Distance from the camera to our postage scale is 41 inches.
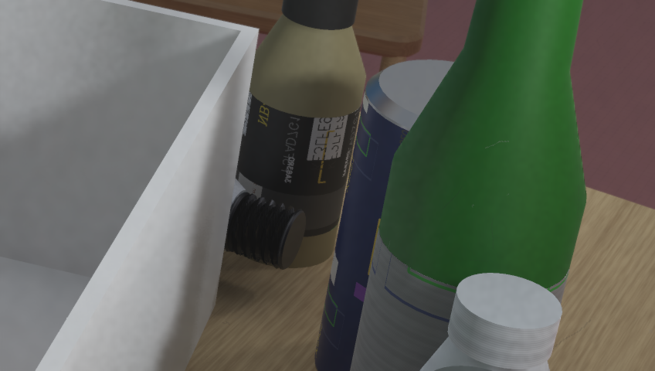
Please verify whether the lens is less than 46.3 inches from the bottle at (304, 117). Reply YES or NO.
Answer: YES.
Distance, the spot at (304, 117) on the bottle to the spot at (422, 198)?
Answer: Just about 8.2 inches.
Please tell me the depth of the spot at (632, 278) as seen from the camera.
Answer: 32.4 inches or so.
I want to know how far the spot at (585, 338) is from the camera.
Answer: The camera is 30.2 inches from the spot at (585, 338).
